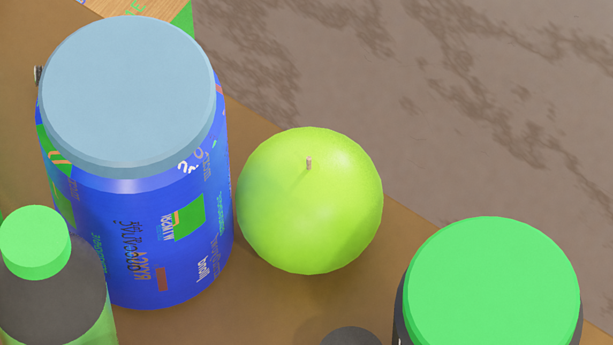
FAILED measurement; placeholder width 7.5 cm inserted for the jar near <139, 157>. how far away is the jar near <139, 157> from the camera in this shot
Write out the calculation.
Physical size ≈ 8.3 cm
Opposite edges: (47, 175), (227, 149)
Size in the image = sqrt((227 - 47)^2 + (175 - 149)^2) = 182 px
Focal length ≈ 2140 px
Distance from the camera = focal length * physical size / size in the image = 2140 * 8.3 / 182 = 97.6 cm
